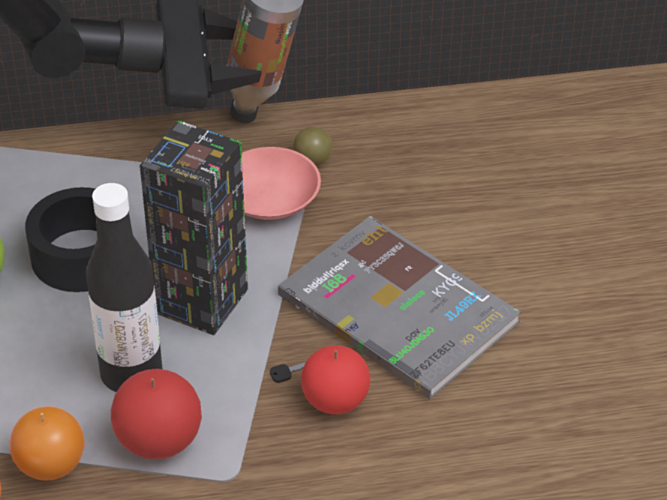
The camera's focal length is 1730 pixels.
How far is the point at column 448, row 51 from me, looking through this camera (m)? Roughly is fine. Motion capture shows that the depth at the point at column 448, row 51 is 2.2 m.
2.2 m
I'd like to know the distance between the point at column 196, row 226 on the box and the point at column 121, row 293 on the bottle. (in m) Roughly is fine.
approx. 0.1 m
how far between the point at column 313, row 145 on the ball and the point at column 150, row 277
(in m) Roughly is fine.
approx. 0.3 m
